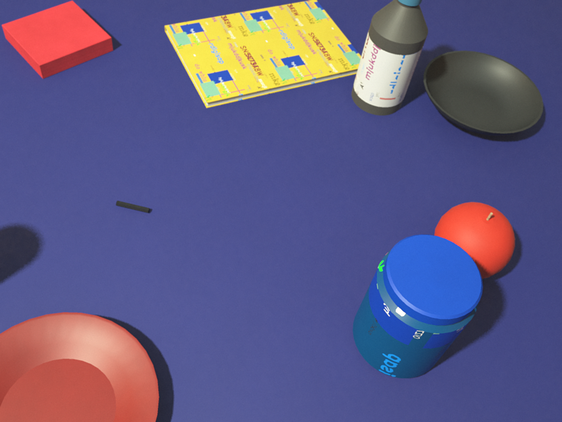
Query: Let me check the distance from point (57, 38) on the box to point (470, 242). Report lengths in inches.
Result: ~22.3 inches
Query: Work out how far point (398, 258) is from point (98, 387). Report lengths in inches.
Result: ~11.2 inches
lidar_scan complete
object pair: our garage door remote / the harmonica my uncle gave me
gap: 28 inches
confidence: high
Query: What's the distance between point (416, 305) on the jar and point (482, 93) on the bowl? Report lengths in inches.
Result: ~18.2 inches
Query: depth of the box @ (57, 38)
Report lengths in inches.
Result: ~30 inches
